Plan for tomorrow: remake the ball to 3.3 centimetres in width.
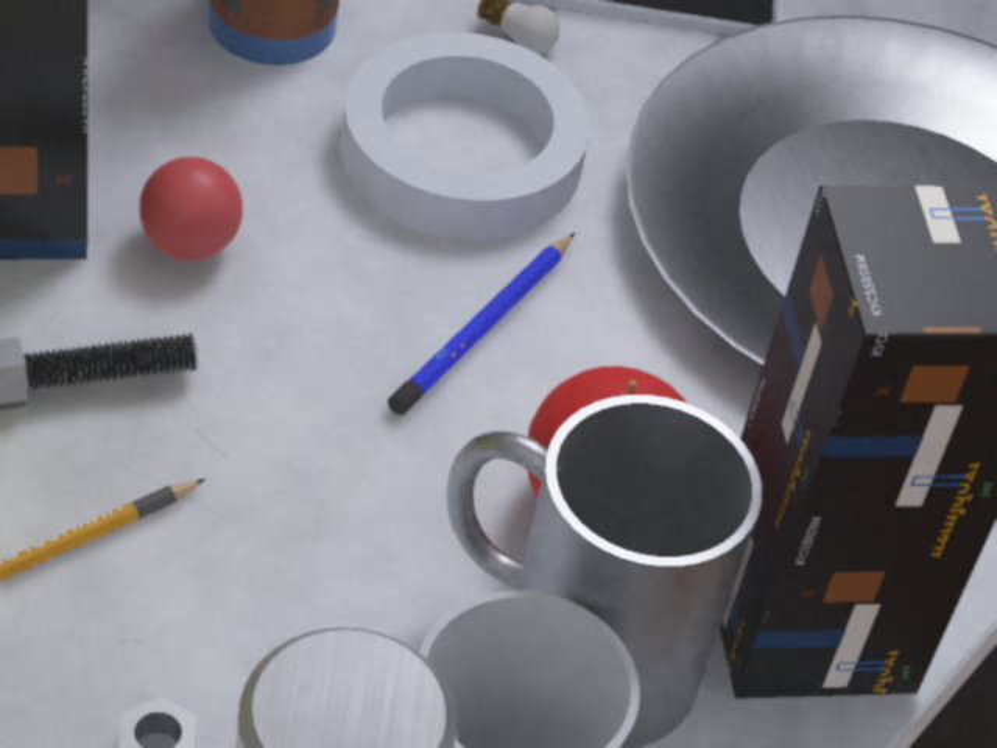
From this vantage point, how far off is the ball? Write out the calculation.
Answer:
Real size ≈ 4.2 cm
Edge pixels: (139, 208), (242, 208)
Apparent size = 242 - 139 = 103 px
Focal length ≈ 2410 px
Depth = focal length * real size / apparent size = 2410 * 4.2 / 103 = 98.3 cm
